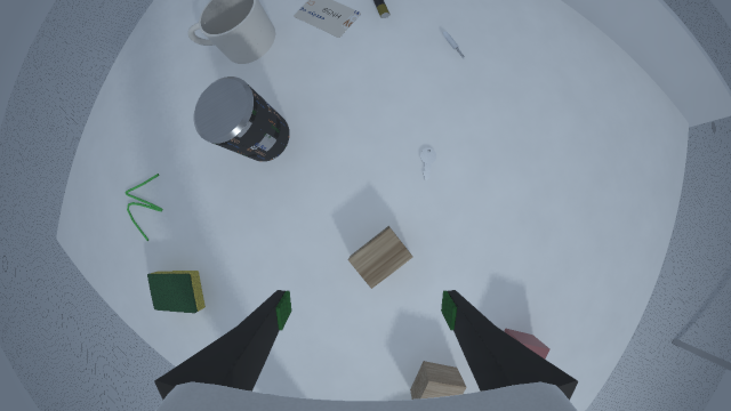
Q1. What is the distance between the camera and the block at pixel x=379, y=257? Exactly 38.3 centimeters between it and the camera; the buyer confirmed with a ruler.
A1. That's 38.3 centimeters.

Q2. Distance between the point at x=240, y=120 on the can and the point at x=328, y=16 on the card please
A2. It comes to 28.9 centimeters.

